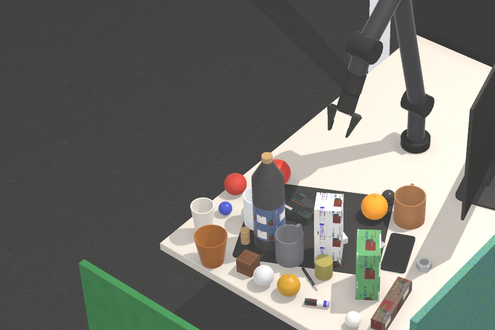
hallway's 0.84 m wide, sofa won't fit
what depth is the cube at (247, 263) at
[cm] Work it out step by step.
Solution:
Real span ≈ 5.9 cm
Edges: (237, 258), (257, 267)
Span in pixels = √((257 − 237)² + (267 − 258)²) = 22 px
Focal length ≈ 1450 px
Distance from the camera = focal length × real span ÷ span in pixels = 1450 × 5.9 ÷ 22 = 388.9 cm
